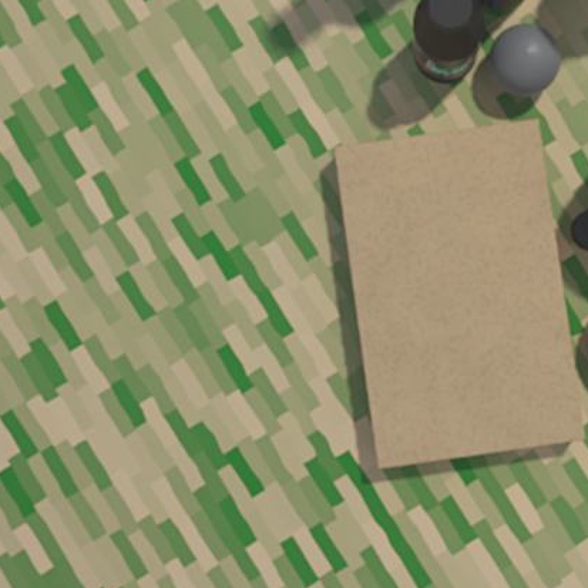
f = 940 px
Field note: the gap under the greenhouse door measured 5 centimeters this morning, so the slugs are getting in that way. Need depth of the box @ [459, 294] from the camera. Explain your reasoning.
Real span ≈ 15.9 cm
Endpoints: (357, 307), (561, 279)
Span in pixels = sqrt((561 - 357)^2 + (307 - 279)^2) = 206 px
Depth = focal length * real span / span in pixels = 940 * 15.9 / 206 = 72.6 cm
